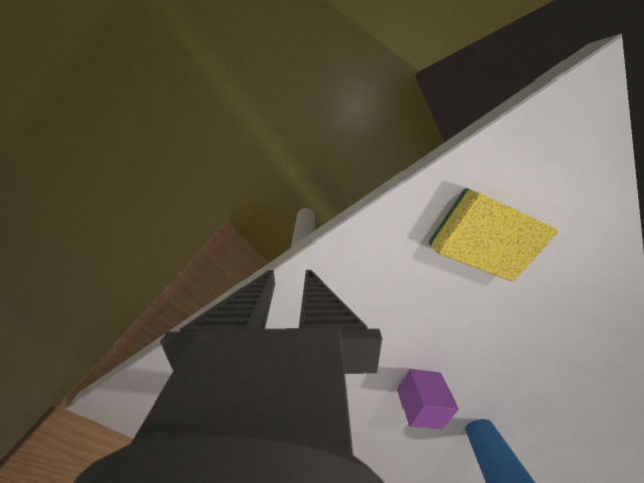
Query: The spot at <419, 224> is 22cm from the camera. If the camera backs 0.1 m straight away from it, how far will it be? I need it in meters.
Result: 0.32
